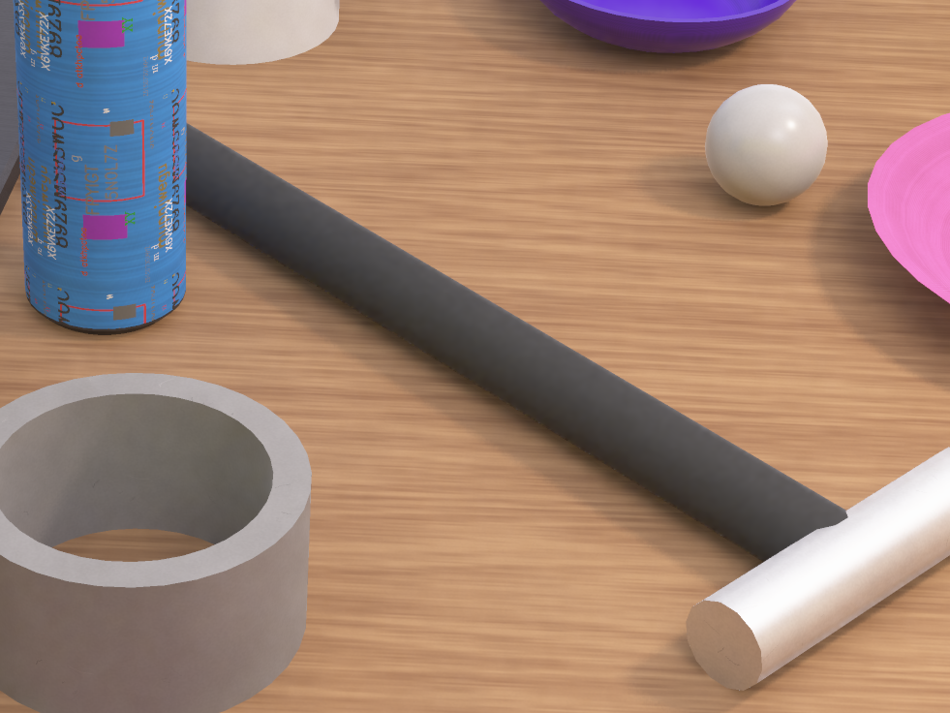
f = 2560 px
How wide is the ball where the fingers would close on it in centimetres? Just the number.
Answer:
4.2
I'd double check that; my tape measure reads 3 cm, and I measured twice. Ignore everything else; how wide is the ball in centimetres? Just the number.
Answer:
3
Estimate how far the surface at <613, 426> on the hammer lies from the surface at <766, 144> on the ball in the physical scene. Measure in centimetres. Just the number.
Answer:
12.1
